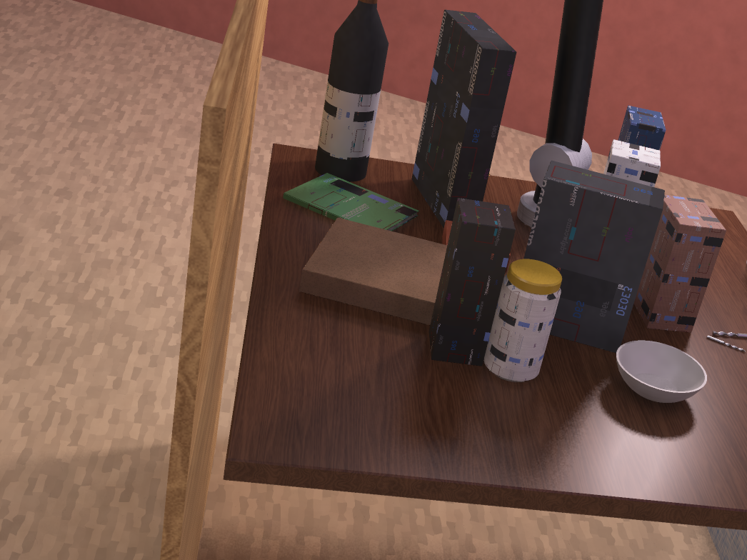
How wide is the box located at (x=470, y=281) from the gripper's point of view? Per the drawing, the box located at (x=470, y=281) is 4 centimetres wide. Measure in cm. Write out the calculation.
Real size ~ 4.0 cm (as stated)
There's nothing to calculate: the width is 4.0 cm.
